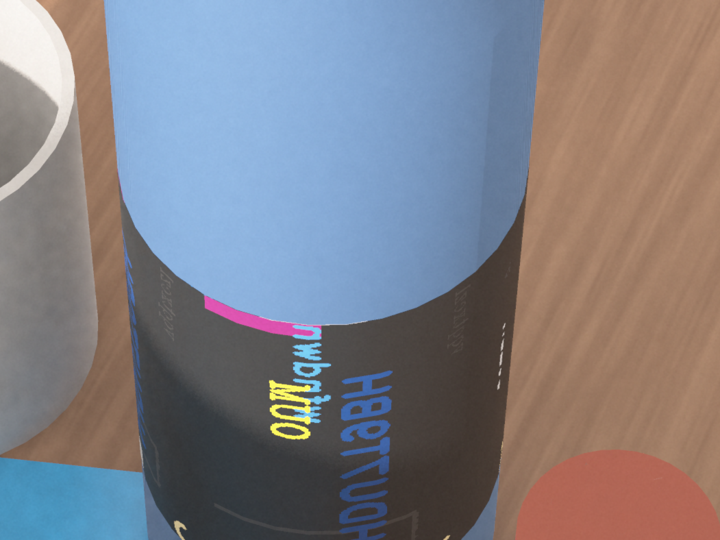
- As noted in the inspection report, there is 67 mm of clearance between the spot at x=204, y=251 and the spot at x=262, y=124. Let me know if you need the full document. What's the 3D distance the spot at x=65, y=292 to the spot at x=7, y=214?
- 68 mm
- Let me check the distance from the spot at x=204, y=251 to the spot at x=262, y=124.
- 67 mm
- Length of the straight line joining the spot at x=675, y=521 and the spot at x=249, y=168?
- 228 mm
